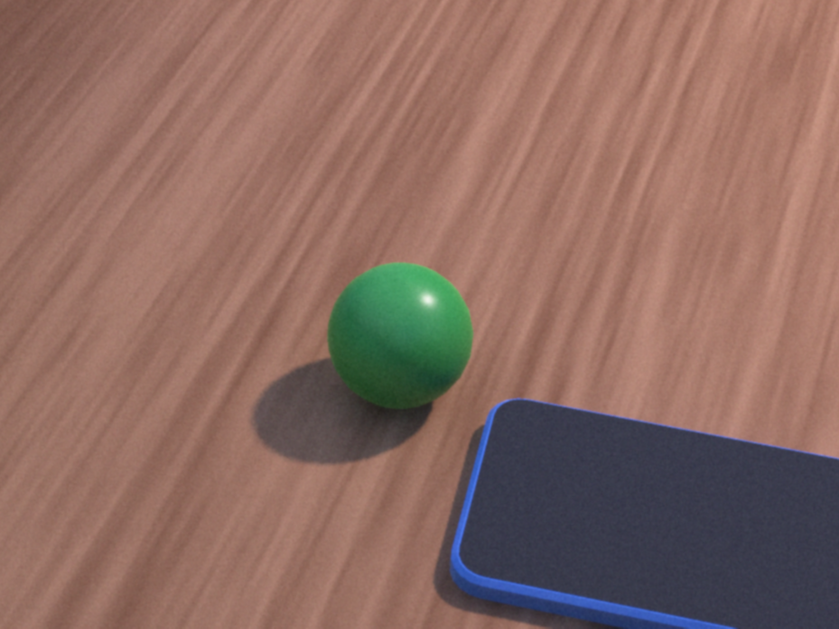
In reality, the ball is 42 millimetres wide.
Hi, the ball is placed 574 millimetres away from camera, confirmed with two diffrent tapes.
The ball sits 574 millimetres from the camera.
